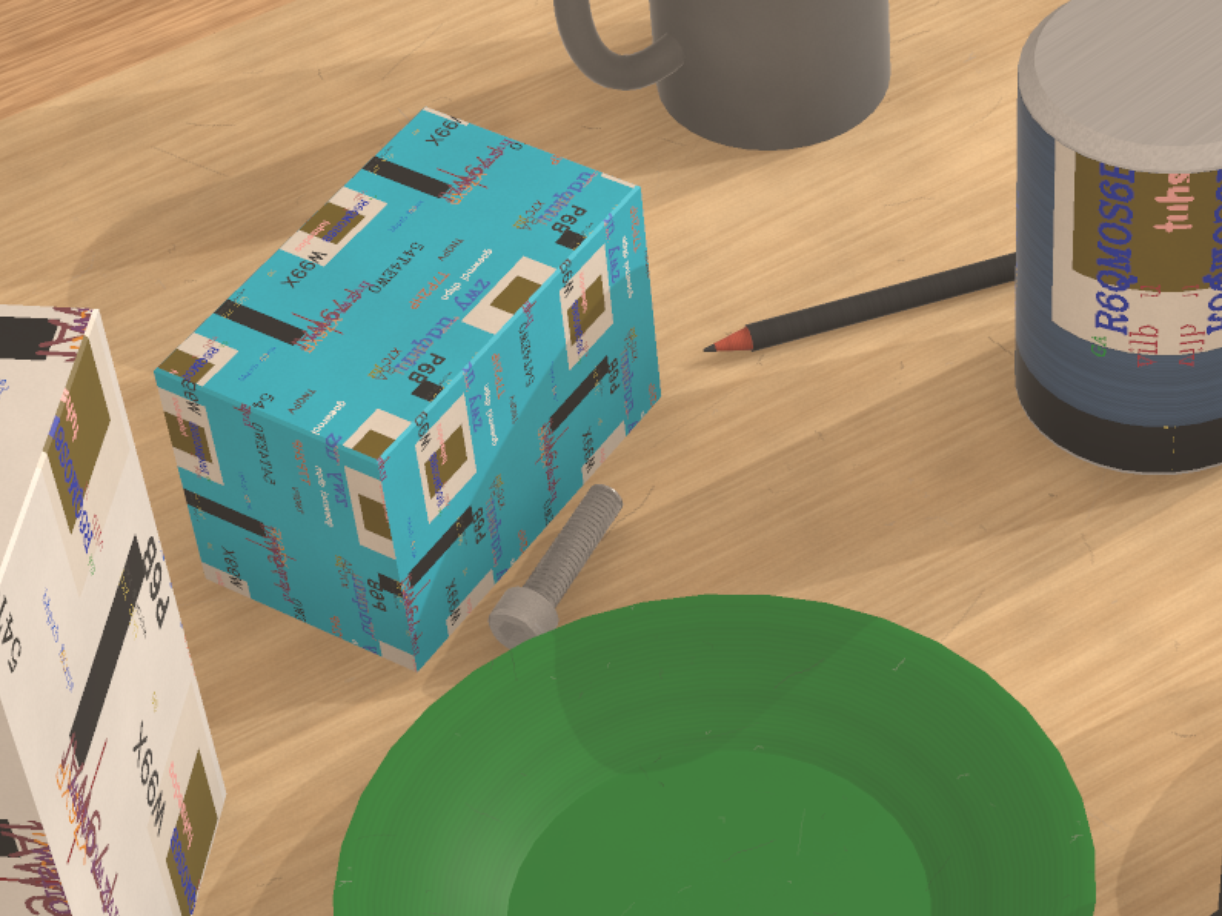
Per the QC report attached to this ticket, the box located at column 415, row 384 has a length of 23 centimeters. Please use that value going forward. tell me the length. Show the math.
Actual size ≈ 23.0 cm (your figure)
No estimate is needed, so the answer is 23.0 cm.
